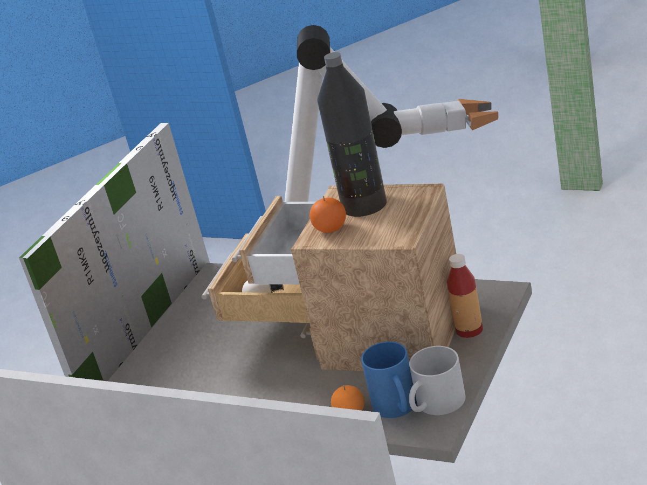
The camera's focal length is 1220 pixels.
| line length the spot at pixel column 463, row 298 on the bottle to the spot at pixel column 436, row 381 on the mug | 0.8 ft |
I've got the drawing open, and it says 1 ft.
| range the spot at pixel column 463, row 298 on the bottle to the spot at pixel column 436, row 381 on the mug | 1 ft |
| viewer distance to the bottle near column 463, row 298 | 10.1 ft |
